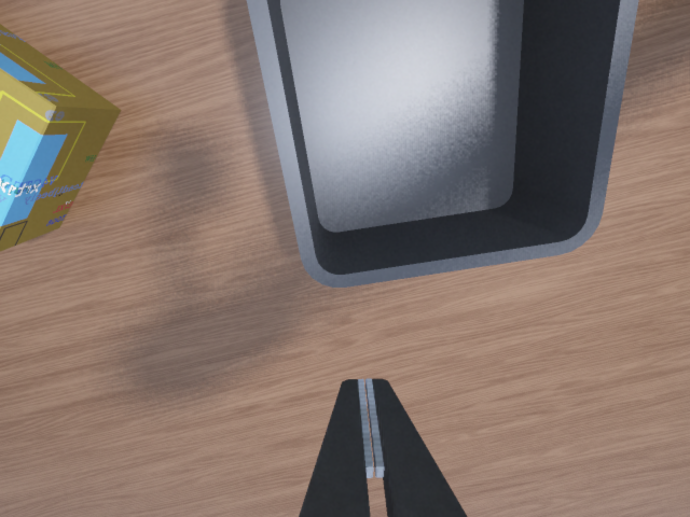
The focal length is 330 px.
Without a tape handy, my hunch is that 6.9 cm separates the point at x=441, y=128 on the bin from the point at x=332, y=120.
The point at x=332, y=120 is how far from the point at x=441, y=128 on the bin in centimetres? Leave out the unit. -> 7.3
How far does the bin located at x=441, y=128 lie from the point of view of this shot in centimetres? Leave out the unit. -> 22
